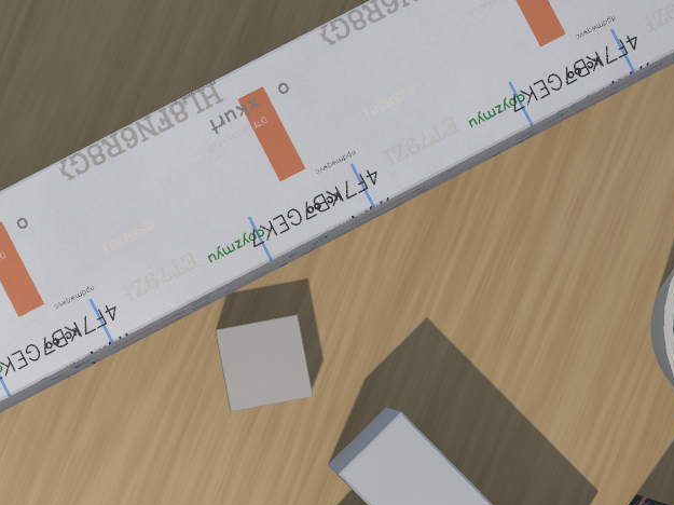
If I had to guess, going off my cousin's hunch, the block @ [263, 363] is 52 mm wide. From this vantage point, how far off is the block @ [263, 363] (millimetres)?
891
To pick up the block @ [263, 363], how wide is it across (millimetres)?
29
